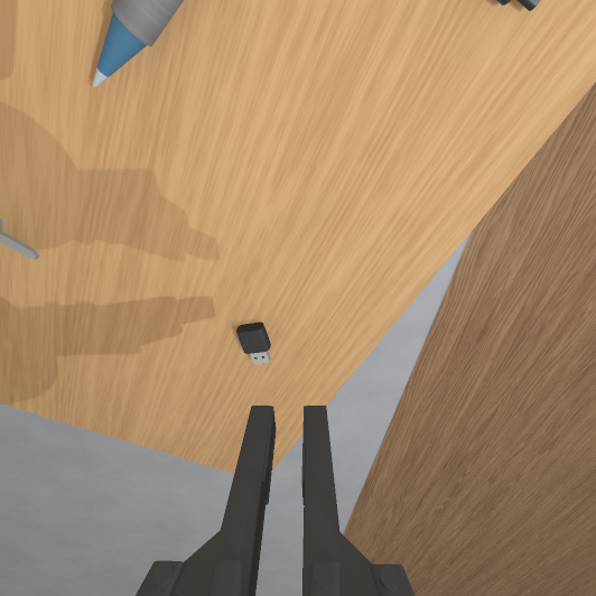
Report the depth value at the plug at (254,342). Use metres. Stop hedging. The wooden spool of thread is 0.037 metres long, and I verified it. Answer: about 0.225 metres
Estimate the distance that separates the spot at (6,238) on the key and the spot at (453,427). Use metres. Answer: about 1.482 metres
